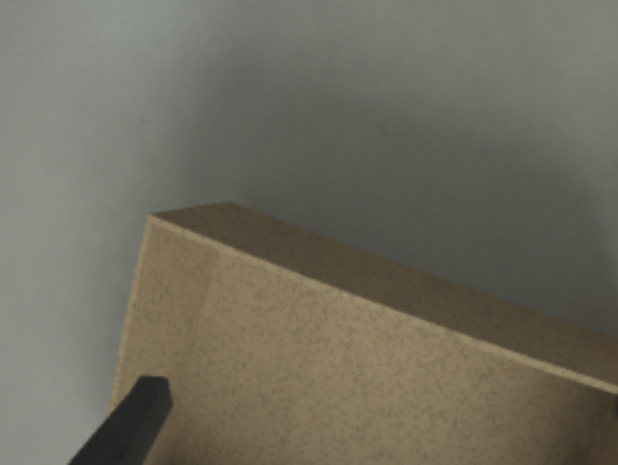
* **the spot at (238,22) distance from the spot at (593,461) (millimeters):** 242
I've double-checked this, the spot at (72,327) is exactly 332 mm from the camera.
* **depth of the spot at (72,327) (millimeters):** 332
